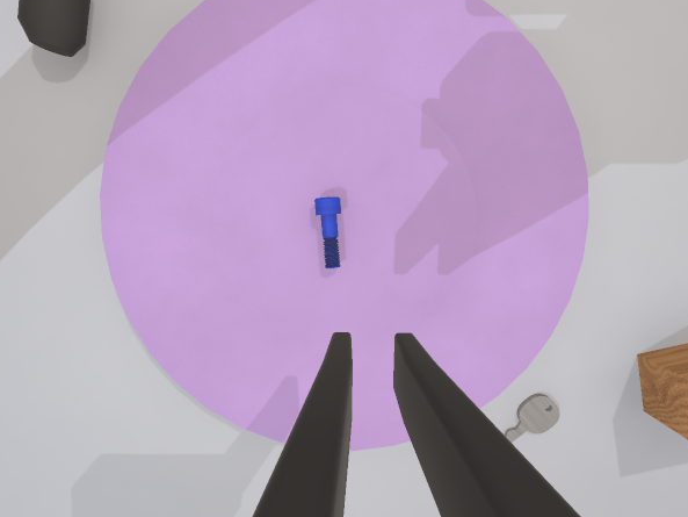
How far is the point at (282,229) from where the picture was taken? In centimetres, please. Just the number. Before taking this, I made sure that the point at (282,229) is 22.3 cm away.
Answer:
22.3
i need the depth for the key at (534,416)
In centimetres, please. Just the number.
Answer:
24.2
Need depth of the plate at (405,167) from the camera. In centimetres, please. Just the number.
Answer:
21.9
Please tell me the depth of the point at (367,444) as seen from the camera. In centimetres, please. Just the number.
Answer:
22.7
